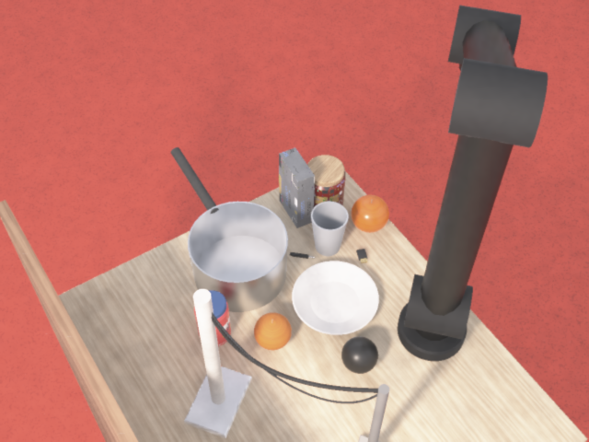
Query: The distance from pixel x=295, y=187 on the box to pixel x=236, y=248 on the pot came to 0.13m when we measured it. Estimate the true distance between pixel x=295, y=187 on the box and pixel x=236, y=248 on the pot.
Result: It comes to 0.13m.
